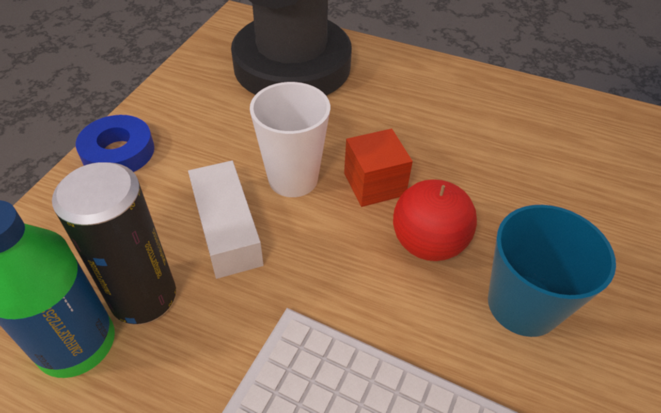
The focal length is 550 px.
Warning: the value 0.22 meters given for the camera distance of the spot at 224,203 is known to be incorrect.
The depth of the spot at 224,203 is 0.47 meters.
